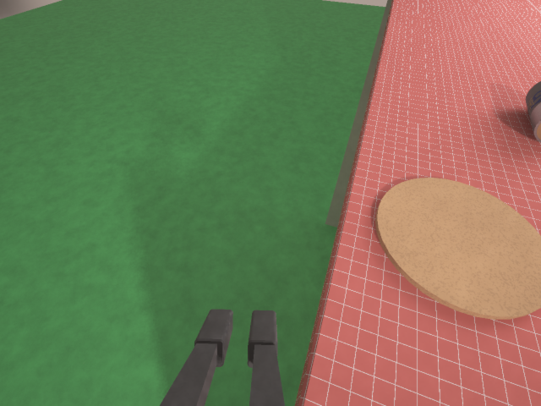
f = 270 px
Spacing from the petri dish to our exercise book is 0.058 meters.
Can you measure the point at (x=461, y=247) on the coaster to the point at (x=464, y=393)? 0.075 meters.
